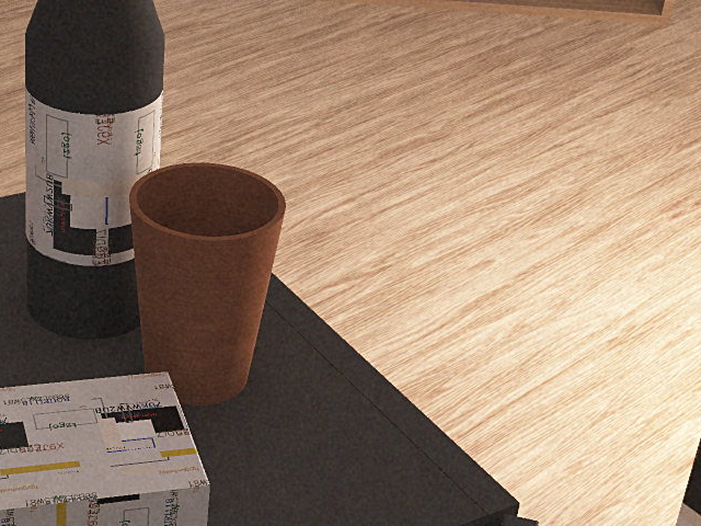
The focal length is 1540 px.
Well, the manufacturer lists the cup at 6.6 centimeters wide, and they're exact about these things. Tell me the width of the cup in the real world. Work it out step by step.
Actual size = 6.6 cm (your figure)
Answer: 6.6 cm
